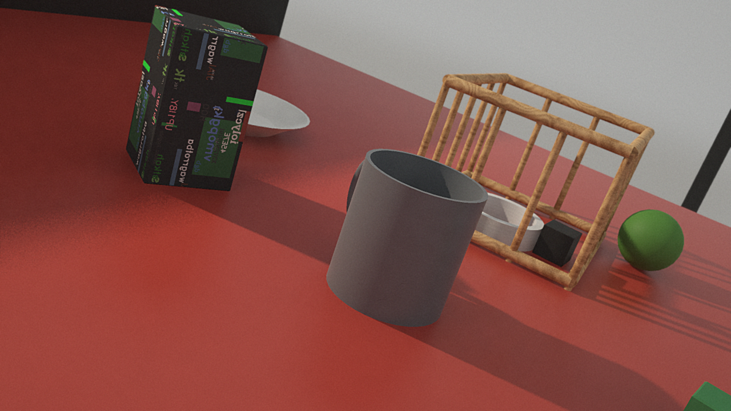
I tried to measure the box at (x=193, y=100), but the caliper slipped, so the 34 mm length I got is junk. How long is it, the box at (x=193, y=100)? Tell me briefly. It comes to about 141 mm.
